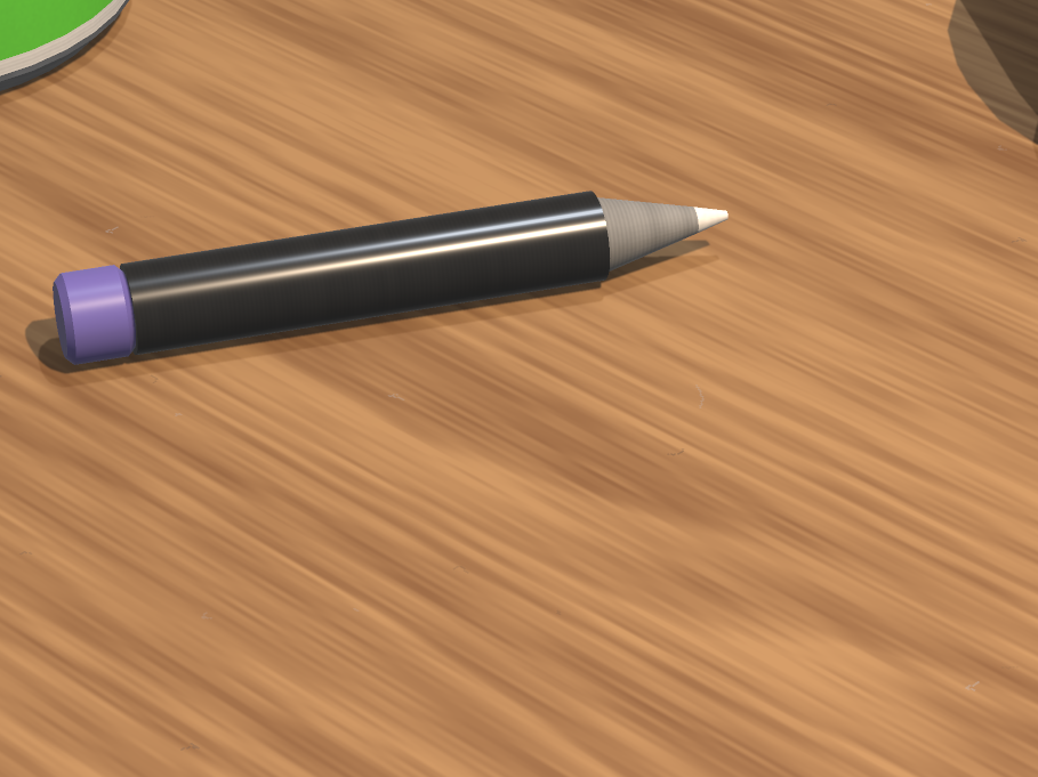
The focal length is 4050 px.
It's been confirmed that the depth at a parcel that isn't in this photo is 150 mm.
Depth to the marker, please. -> about 536 mm
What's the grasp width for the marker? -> about 12 mm
